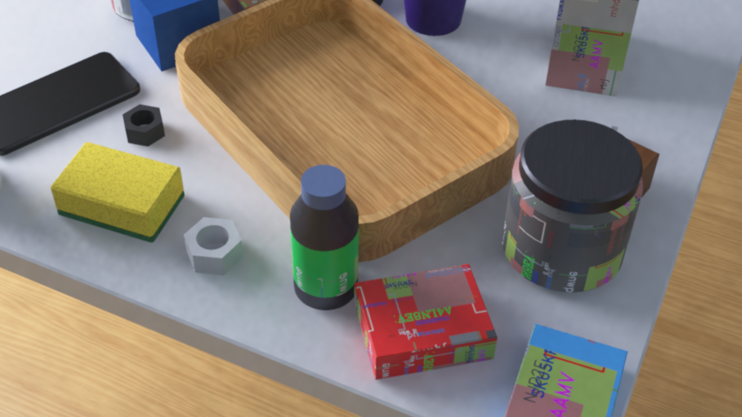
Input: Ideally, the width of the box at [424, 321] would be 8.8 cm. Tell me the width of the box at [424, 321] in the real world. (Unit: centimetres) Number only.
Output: 8.7
